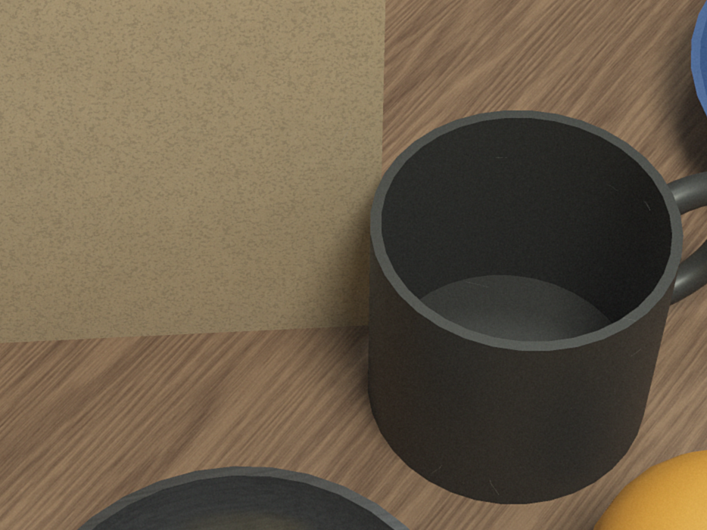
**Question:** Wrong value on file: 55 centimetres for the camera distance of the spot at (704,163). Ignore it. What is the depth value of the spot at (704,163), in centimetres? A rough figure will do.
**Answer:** roughly 61 centimetres

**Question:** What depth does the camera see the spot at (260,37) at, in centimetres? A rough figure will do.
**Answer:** roughly 46 centimetres

